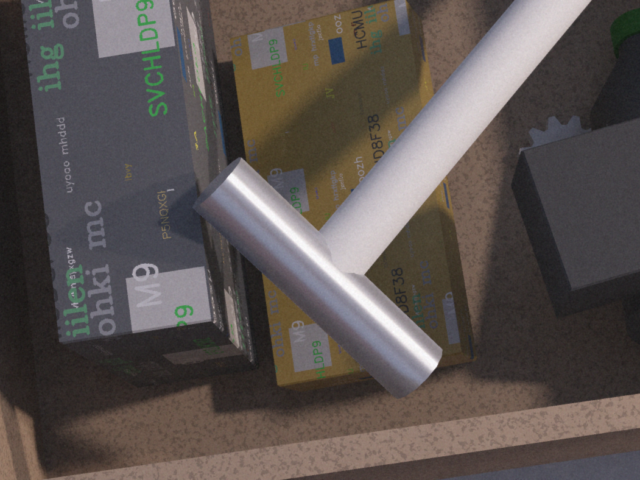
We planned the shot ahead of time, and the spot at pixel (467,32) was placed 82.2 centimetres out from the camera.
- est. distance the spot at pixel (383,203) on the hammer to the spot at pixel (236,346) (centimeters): 10.6
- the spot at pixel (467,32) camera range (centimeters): 82.2
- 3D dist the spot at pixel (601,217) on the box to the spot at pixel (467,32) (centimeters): 18.9
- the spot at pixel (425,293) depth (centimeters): 73.7
